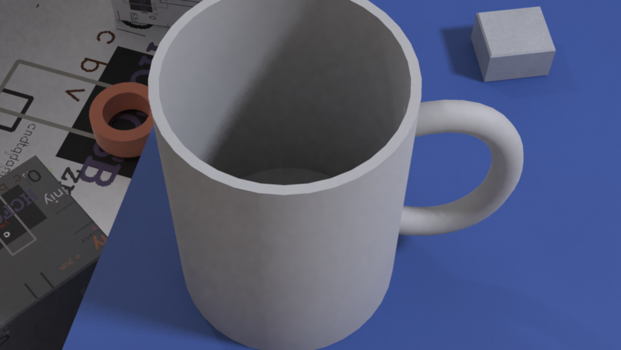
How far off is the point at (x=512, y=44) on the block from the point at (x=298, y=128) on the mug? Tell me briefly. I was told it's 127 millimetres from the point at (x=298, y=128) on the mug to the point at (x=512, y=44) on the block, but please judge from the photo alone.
100 millimetres
